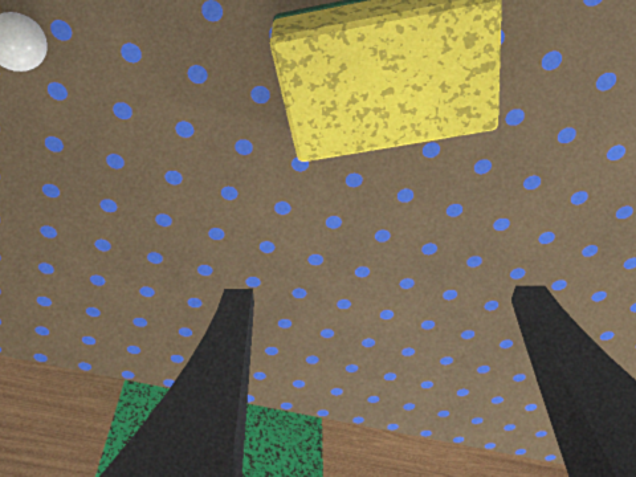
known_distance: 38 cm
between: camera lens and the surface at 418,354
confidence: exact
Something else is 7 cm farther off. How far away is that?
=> 45 cm.
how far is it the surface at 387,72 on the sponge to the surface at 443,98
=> About 3 cm.
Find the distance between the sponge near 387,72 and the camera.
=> About 22 cm.
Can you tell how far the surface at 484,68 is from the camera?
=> About 22 cm.
